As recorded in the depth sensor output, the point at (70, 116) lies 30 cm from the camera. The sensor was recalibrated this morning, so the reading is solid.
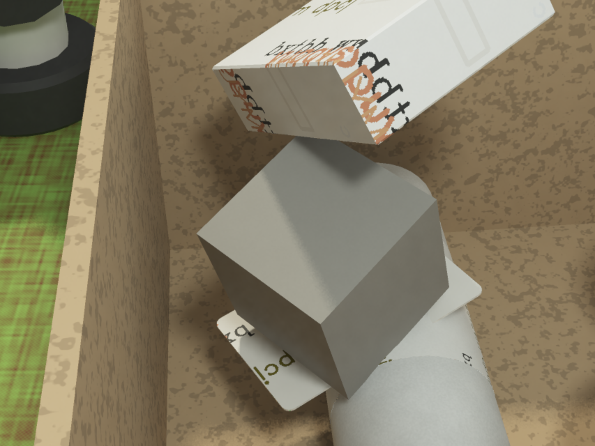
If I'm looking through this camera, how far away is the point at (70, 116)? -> 30 cm.
